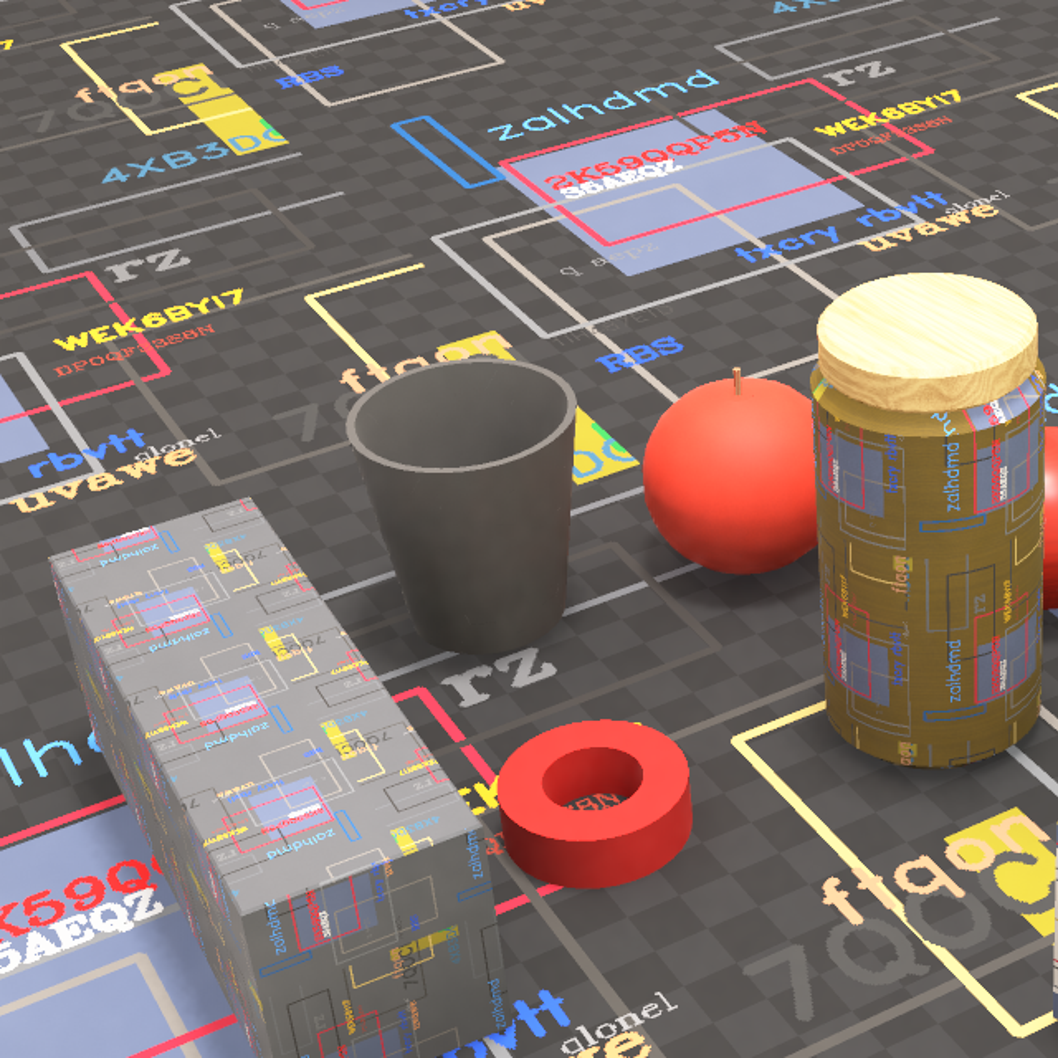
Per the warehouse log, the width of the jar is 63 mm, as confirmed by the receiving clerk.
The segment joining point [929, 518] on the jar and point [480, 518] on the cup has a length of 152 mm.
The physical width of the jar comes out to 63 mm.
